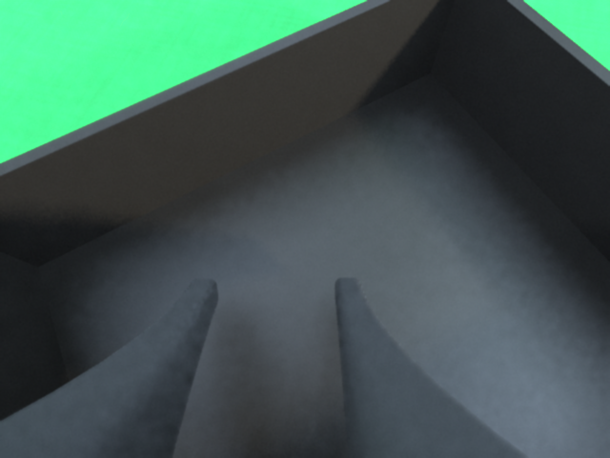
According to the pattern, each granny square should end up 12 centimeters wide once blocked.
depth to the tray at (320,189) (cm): 13
